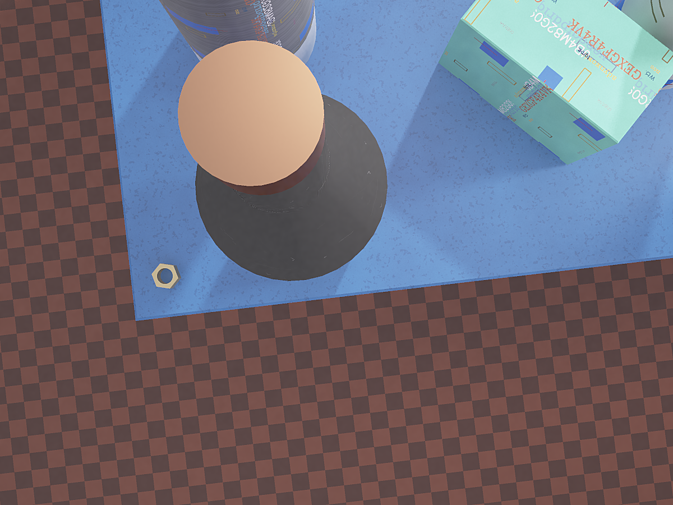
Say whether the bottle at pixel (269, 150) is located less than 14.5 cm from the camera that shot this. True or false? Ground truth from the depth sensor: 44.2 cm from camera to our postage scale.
True

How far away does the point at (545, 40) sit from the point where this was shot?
Its depth is about 34.9 cm.

